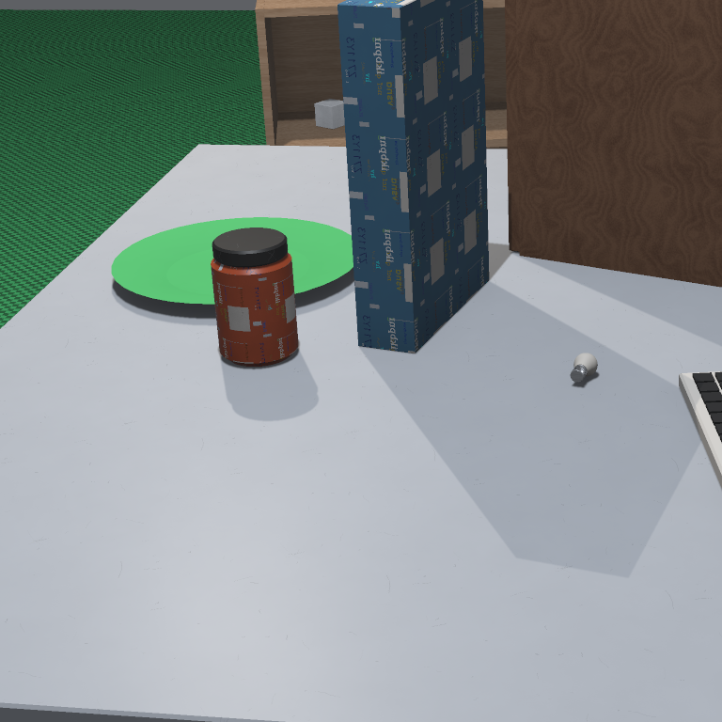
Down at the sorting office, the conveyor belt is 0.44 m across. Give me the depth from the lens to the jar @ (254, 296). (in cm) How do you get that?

Physical span ≈ 6.8 cm
Edge pixels: (214, 300), (293, 293)
Span in the image = √((293 - 214)² + (300 - 293)²) = 79 px
Focal length ≈ 1520 px
Distance = focal length × physical span / span in the image = 1520 × 6.8 / 79 = 130.8 cm
